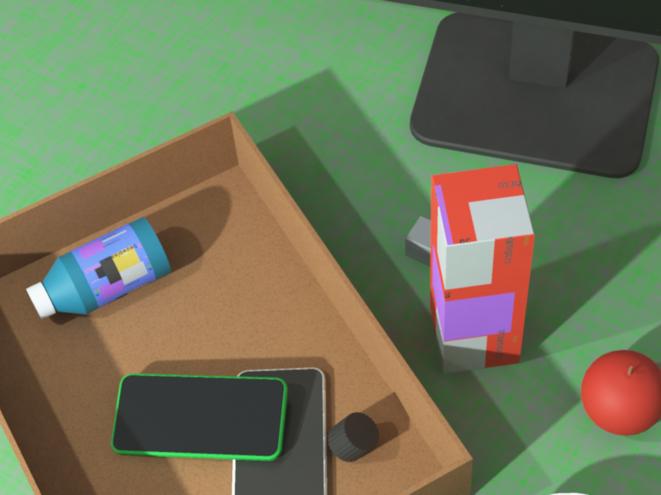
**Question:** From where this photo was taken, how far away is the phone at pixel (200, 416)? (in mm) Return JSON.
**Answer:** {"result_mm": 1138}

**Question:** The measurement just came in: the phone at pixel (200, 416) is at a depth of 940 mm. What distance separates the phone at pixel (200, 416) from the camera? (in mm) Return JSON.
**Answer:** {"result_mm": 940}

